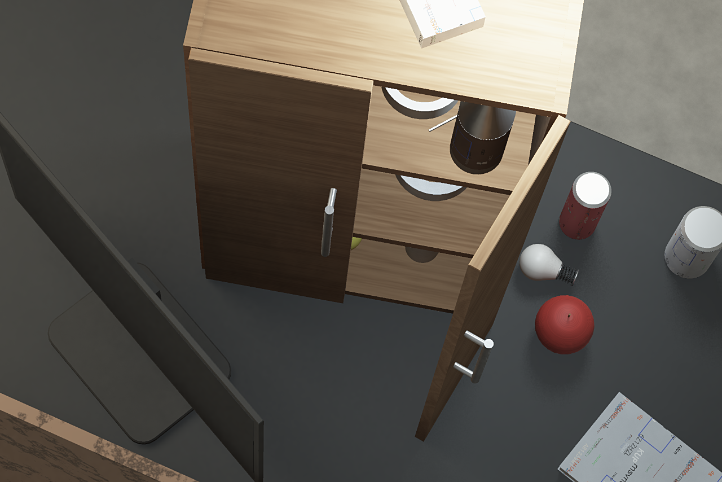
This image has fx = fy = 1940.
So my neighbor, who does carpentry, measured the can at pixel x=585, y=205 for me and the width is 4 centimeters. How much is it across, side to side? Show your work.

Actual span = 4.0 cm (given)
There's nothing to calculate: the width is 4.0 cm.
